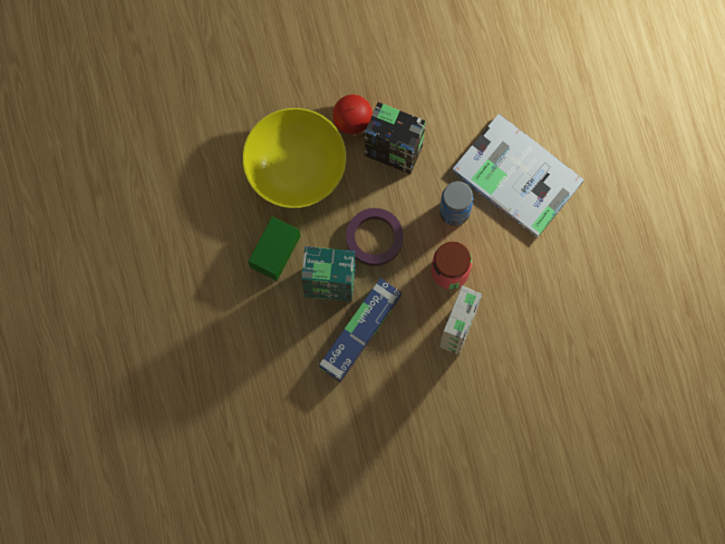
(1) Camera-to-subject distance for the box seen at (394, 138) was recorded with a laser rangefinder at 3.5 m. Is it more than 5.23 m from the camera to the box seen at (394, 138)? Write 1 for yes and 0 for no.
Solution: 0
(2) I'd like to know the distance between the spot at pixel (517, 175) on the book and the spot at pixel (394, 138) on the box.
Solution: I get 0.3 m.
